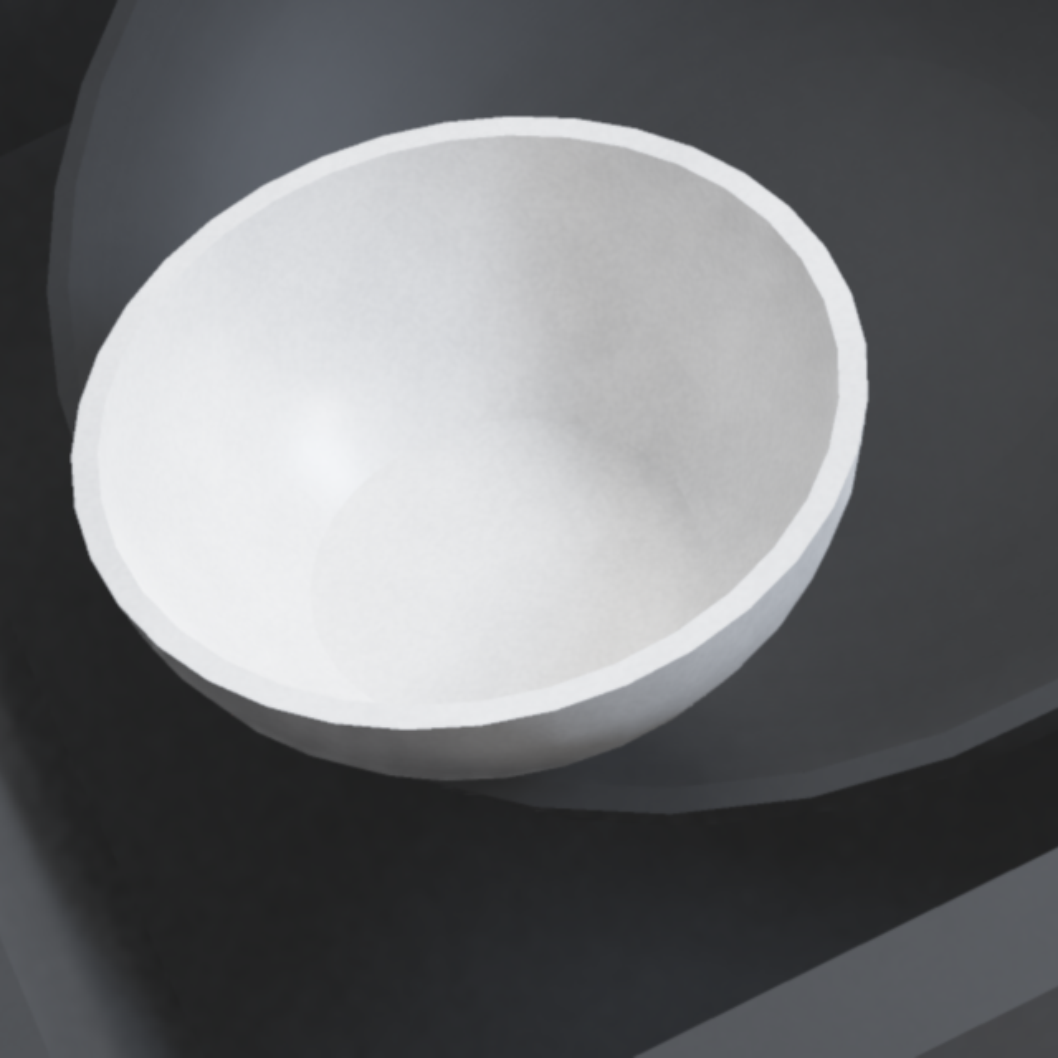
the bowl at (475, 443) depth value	16.4 in
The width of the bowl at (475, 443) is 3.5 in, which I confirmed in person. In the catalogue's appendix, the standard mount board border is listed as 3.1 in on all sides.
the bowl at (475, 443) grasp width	3.5 in
